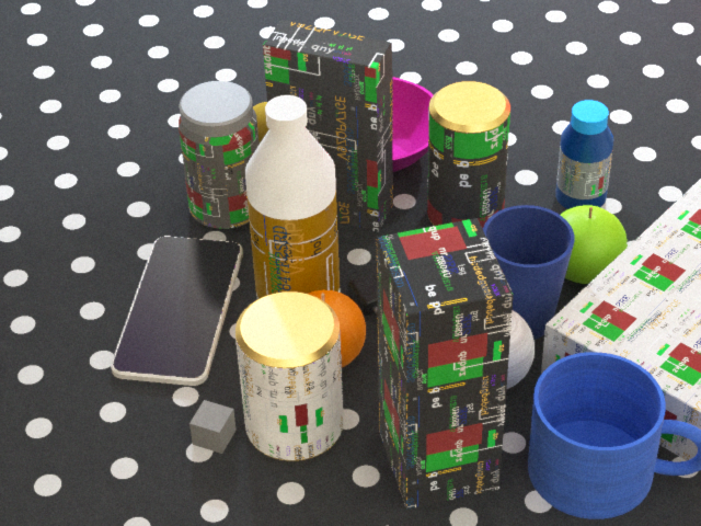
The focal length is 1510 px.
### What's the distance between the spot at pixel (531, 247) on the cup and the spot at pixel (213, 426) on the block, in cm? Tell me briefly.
About 29.3 cm, straight-line.

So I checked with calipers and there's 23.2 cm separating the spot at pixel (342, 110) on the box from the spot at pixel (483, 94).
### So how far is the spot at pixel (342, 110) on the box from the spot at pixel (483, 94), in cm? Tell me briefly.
Straight line: 23.2 cm.

